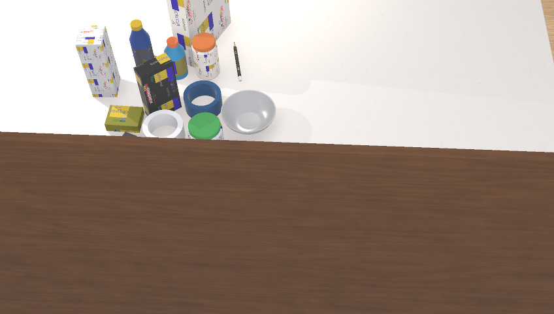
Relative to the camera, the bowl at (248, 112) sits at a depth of 1.96 meters.
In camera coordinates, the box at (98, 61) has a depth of 1.89 meters.
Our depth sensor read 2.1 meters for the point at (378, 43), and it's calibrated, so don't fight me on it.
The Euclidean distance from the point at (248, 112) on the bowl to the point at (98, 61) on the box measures 0.41 meters.
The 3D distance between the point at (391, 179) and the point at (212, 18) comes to 0.9 meters.
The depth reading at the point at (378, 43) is 2.1 meters.
